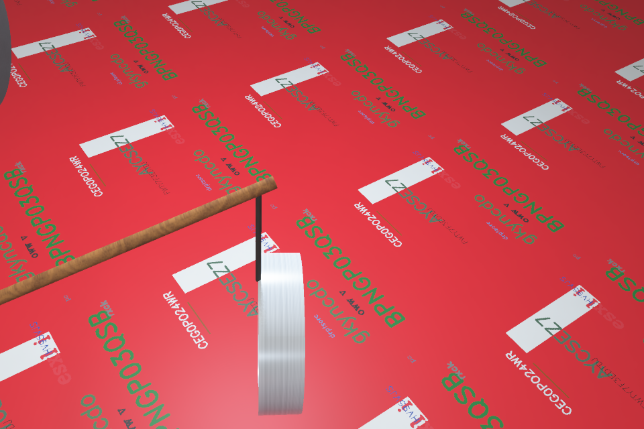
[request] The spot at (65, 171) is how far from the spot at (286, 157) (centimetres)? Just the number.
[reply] 25.9
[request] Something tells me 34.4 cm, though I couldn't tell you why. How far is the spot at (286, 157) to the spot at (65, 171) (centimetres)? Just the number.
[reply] 25.9
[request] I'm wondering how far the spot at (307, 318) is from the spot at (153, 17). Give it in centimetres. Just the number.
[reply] 59.6
